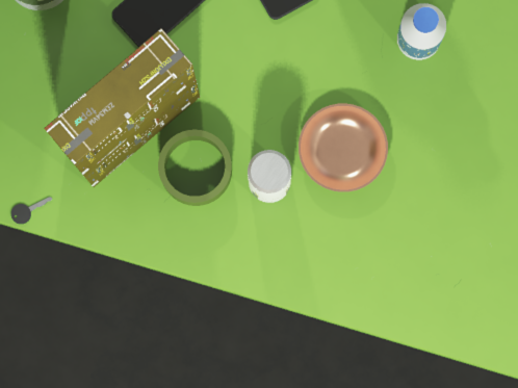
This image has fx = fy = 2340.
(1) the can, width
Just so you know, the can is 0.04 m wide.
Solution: 0.04 m.
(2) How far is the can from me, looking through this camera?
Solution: About 2.21 m.
